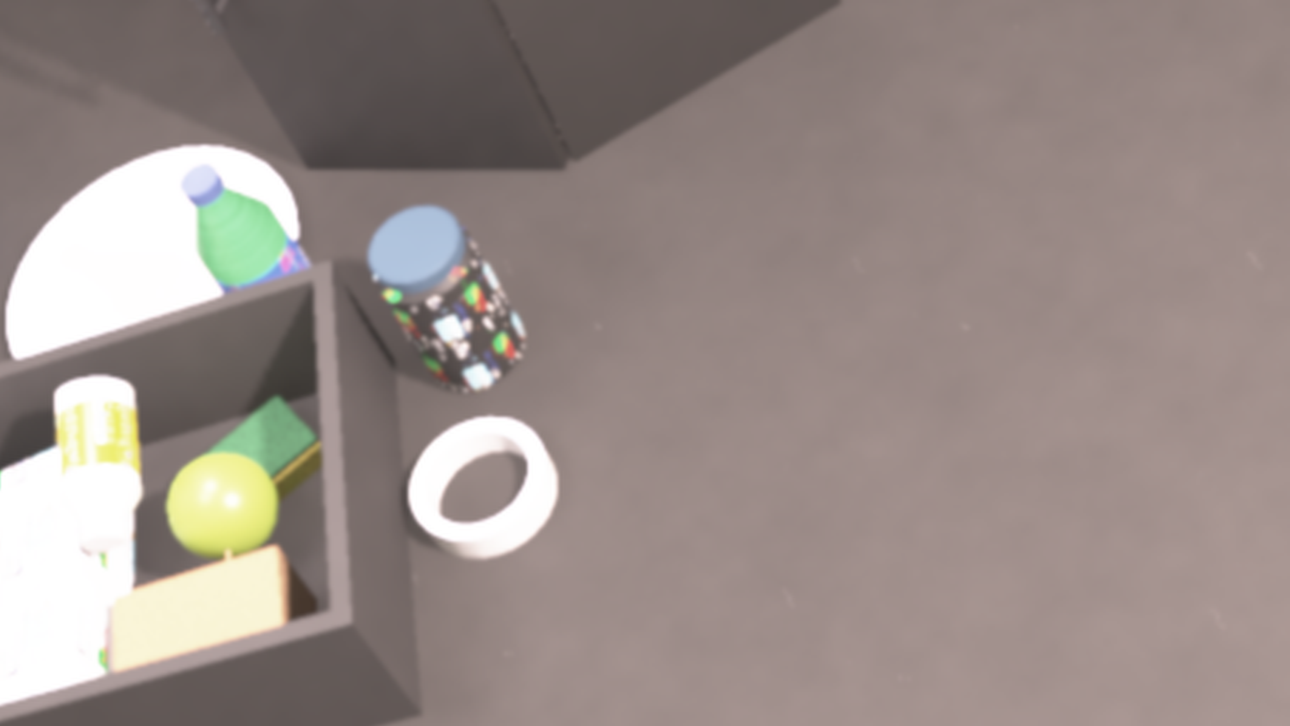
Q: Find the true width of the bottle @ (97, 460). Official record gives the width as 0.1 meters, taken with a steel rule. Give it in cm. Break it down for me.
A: Actual size = 10.0 cm (as stated)
No estimate is needed, so the answer is 10.0 cm.
